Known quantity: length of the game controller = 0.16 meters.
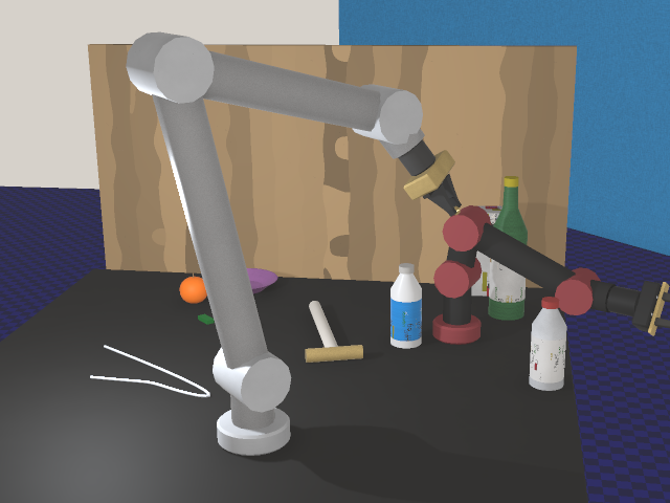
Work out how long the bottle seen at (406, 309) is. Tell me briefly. Maybe 0.17 meters.
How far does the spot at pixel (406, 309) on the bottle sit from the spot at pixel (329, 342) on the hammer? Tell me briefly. Straight line: 0.16 meters.
